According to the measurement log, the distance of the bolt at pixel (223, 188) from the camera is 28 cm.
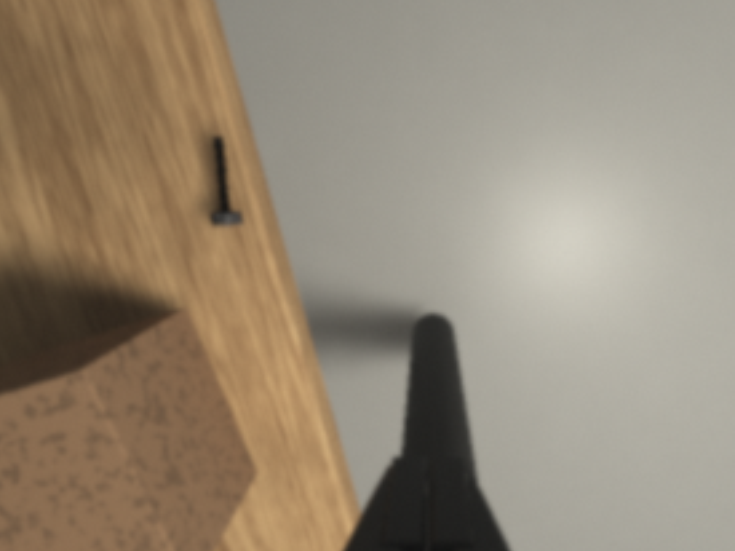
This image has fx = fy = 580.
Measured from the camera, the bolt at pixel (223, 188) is 28 cm away.
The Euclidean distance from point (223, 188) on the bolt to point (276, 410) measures 11.4 cm.
